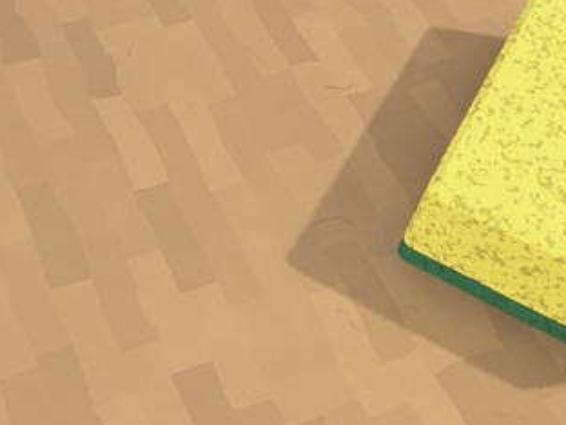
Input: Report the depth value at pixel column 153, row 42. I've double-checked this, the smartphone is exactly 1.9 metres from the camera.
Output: 0.298 metres
